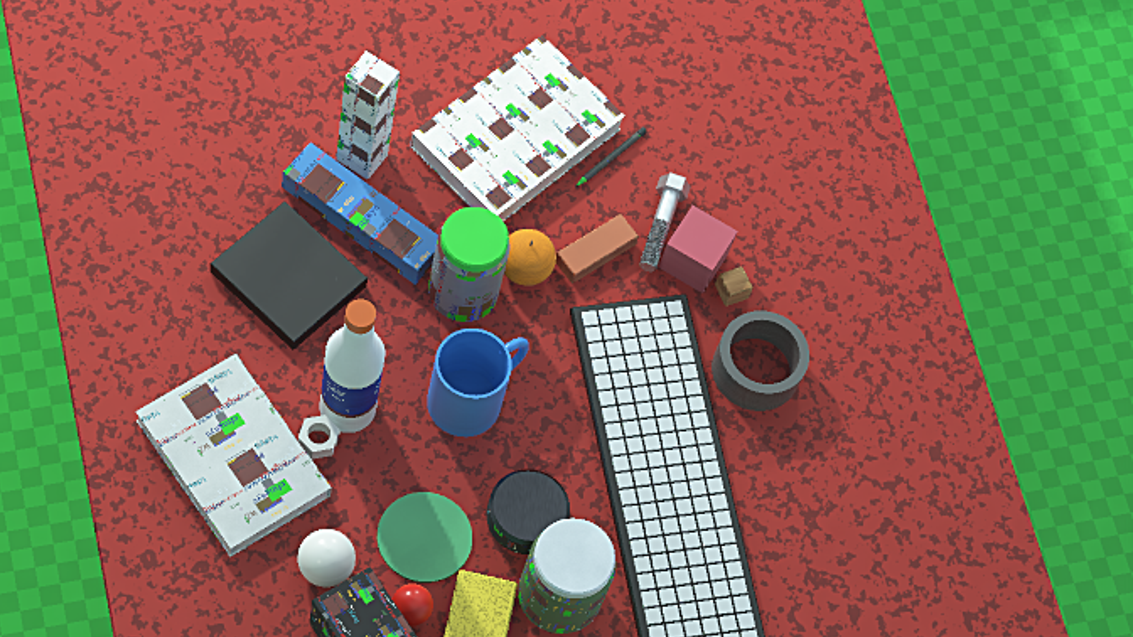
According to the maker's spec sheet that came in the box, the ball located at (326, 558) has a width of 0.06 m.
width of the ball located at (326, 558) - 0.06 m
